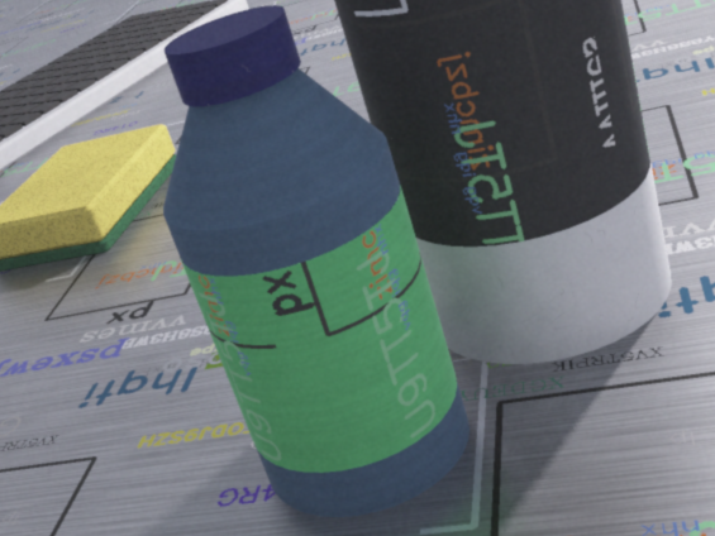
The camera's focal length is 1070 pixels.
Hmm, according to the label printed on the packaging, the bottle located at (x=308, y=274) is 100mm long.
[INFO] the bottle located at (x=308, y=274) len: 100mm
